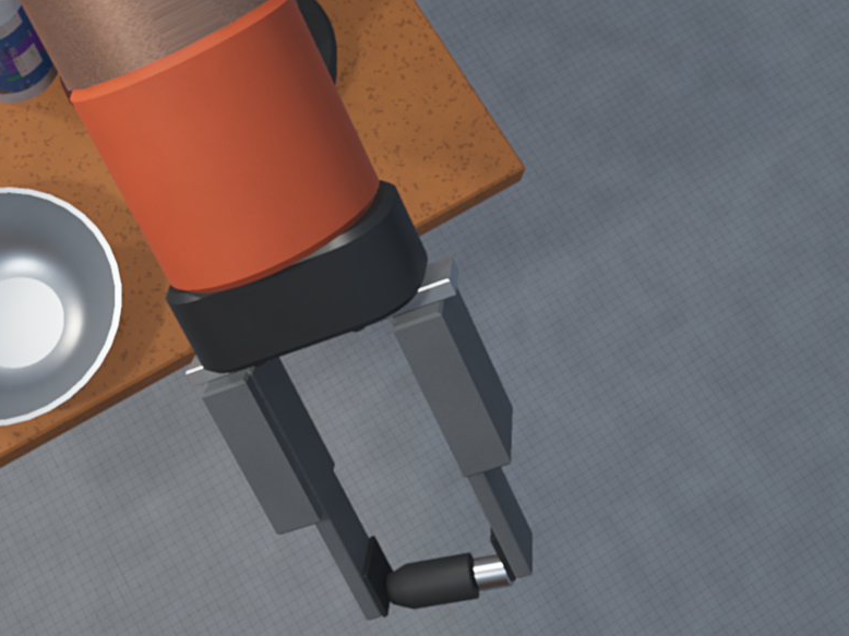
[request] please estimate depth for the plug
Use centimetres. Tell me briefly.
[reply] Looks like 42.5 cm.
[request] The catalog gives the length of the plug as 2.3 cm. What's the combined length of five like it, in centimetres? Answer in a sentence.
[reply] Going by the figure you gave, it's 11.5 cm.
